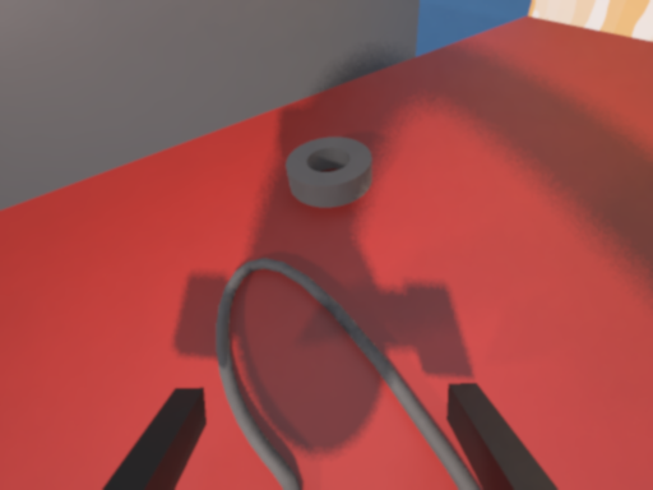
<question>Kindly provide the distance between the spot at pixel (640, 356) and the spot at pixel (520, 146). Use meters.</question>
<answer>About 0.177 m apart.</answer>
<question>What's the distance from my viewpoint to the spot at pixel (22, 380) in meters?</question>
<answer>I'd say 0.187 m.</answer>
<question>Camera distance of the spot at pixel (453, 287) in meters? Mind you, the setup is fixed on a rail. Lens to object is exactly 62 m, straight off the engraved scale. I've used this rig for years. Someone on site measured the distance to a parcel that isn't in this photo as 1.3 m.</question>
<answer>About 0.2 m, going by the photo. Is 62 m a typo?</answer>
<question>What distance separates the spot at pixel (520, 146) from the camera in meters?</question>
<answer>Approximately 0.285 m.</answer>
